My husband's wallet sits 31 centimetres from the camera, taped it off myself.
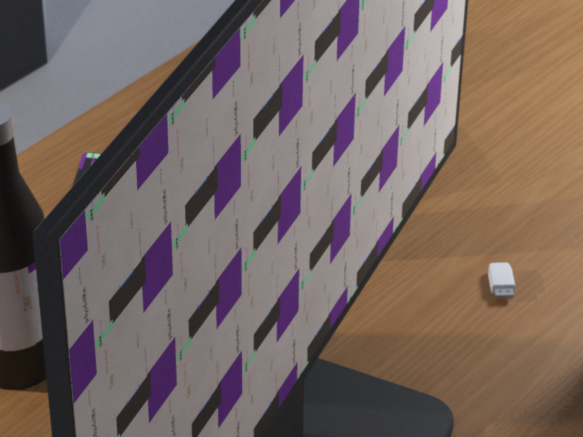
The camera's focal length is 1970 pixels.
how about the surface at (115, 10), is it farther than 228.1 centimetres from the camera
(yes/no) Yes.
